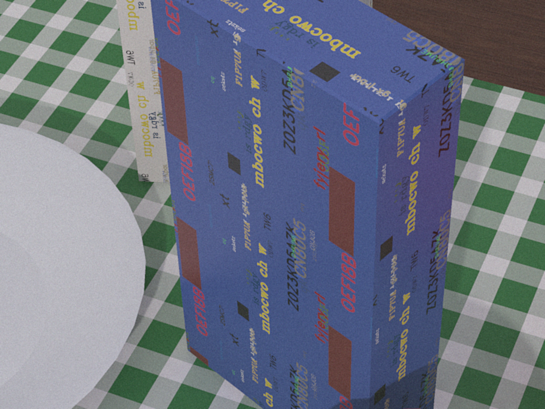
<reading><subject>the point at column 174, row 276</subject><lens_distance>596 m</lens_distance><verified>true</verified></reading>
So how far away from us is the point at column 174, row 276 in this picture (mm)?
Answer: I think there's been a mix-up: it looks like 596 mm, not 596 m.
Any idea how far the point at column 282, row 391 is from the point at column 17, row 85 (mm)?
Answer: 230 mm
